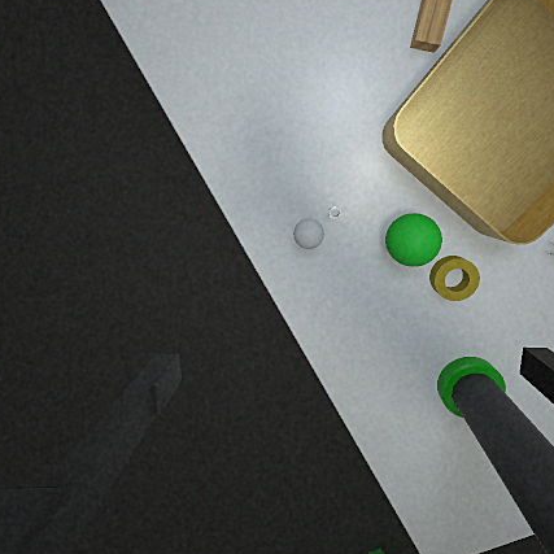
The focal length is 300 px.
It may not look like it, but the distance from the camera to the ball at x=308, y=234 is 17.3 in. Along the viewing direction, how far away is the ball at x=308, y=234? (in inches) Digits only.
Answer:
17.3
